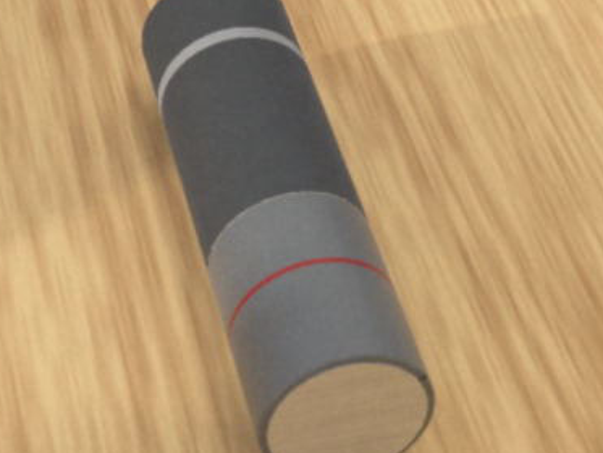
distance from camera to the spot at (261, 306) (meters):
0.201
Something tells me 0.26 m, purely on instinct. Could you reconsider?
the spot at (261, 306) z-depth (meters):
0.201
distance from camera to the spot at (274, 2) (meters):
0.239
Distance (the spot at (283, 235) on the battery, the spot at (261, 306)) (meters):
0.009
